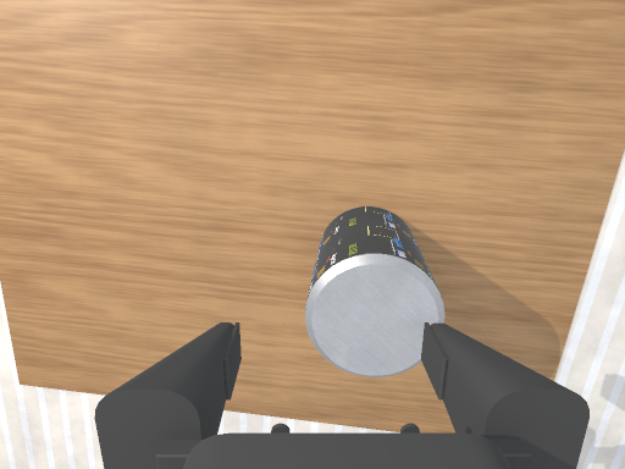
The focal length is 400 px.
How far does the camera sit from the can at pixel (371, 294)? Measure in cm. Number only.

20.8

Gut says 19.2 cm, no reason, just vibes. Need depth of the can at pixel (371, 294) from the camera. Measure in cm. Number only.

20.8

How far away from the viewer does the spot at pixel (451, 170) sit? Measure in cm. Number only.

29.2

